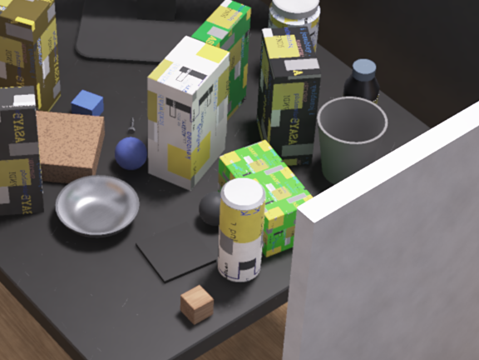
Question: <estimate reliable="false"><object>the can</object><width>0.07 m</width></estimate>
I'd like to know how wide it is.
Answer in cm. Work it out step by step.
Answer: Distance from the camera ~ 168.8 cm
Edge pixels: (219, 229), (263, 231)
Size in pixels = sqrt((263 - 219)**2 + (231 - 229)**2) = 44 px
Focal length ~ 1420 px
True size = distance from the camera * size in pixels / focal length = 168.8 * 44 / 1420 = 5.2 cm
